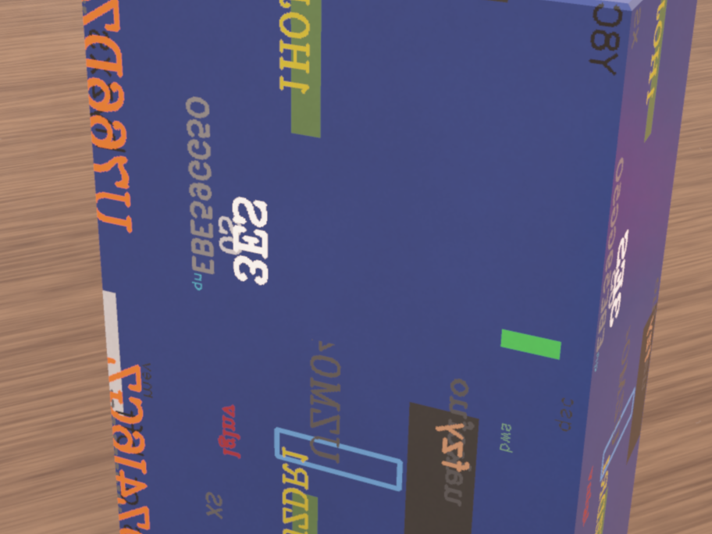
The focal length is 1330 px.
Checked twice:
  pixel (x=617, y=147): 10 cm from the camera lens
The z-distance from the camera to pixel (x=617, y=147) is 10 cm.
